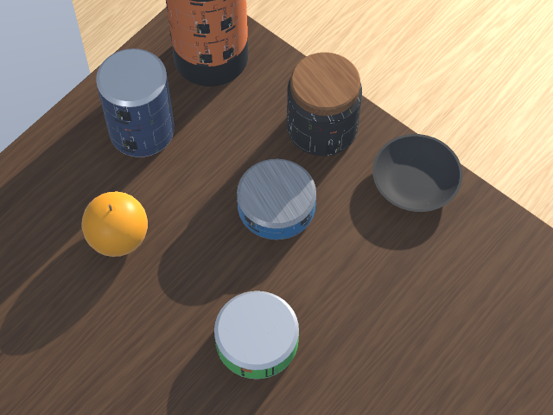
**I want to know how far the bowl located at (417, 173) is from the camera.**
about 1.247 metres

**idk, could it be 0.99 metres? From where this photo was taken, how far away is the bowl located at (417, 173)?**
about 1.247 metres

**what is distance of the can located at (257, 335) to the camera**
about 1.123 metres

